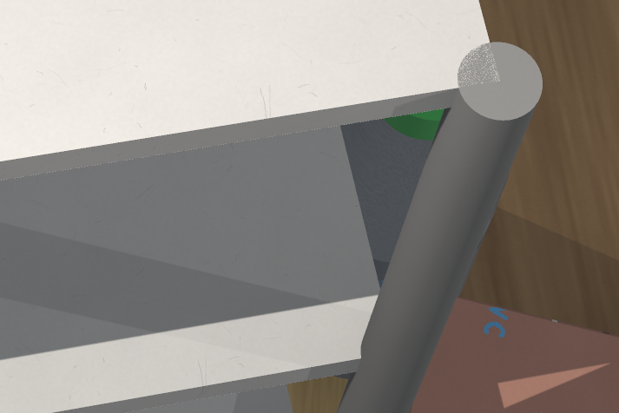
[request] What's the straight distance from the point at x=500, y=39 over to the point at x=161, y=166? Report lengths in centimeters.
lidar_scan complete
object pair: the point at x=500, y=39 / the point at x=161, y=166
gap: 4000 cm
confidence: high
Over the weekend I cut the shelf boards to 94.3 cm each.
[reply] About 36 cm, going by the photo. Is 4000 cm a typo?
